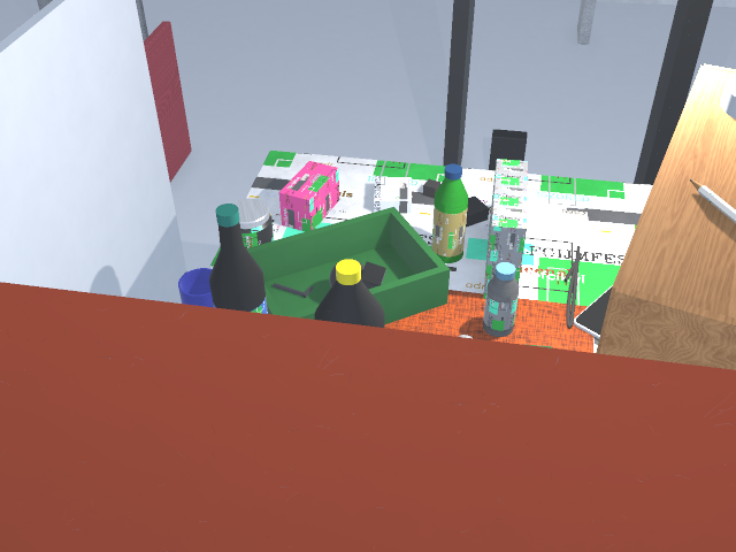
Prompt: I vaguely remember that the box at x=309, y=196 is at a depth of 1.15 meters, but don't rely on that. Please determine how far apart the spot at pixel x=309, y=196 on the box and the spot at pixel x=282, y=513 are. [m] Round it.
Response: approximately 0.89 meters

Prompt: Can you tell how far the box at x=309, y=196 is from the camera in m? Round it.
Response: approximately 1.5 meters

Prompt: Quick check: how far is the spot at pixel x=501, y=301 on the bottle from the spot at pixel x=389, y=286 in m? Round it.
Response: approximately 0.18 meters

